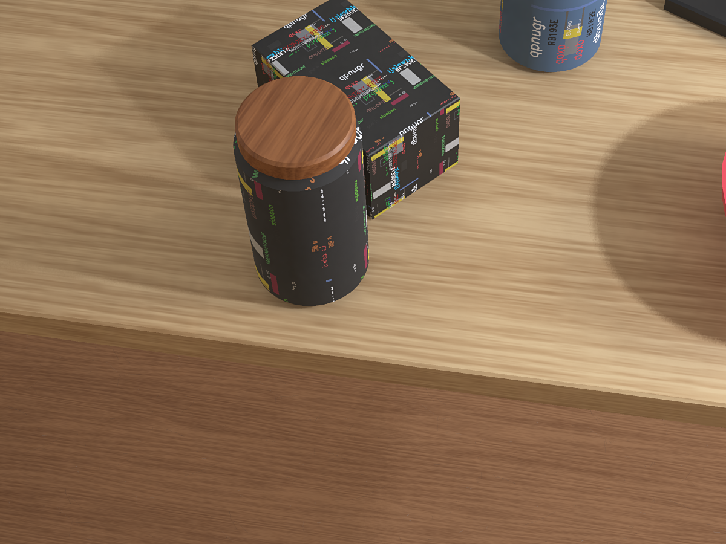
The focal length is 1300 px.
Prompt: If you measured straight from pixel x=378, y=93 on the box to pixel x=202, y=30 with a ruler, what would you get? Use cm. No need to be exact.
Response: 21 centimeters

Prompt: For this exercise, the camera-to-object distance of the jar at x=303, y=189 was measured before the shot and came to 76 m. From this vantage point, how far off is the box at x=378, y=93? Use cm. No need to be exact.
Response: 88 centimeters

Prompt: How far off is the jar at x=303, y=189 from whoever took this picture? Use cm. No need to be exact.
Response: About 76 centimeters, going by the photo. Is 76 m a typo?

